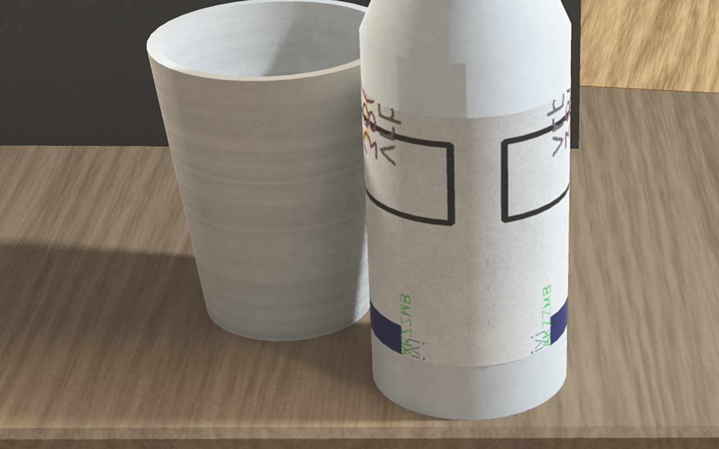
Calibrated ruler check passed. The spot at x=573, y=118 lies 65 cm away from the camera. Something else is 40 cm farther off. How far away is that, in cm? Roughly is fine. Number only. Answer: 105
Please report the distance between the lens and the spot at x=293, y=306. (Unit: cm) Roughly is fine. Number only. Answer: 52
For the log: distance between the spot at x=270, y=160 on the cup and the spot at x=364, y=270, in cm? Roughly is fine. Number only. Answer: 6
